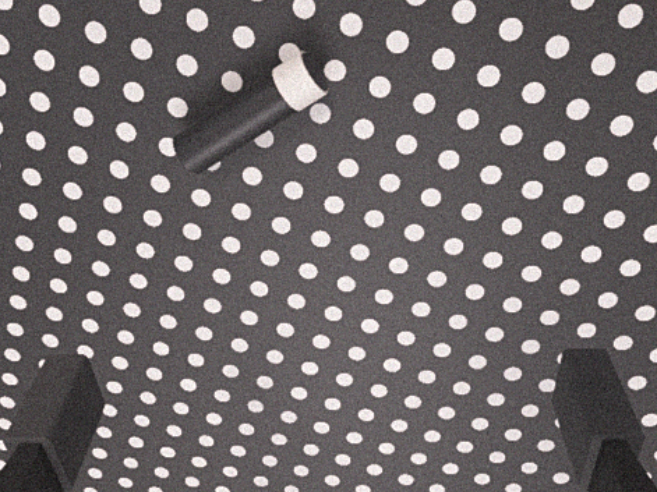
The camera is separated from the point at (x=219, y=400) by 27.2 centimetres.
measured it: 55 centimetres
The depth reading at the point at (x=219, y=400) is 55 centimetres.
